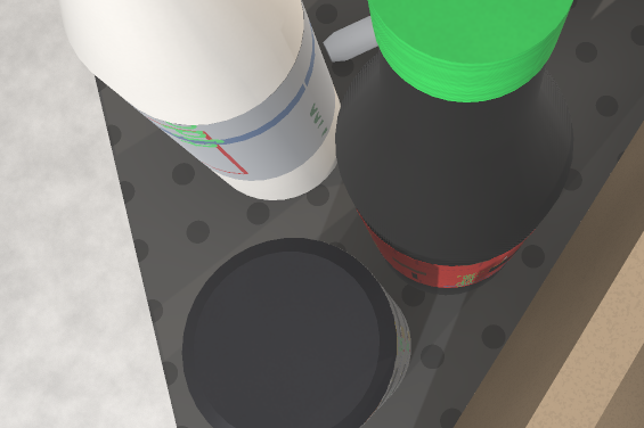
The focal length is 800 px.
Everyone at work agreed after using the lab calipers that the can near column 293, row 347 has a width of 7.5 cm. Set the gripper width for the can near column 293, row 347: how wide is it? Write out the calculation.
Physical size ≈ 7.5 cm (from the question)
There's nothing to calculate: the width is 7.5 cm.
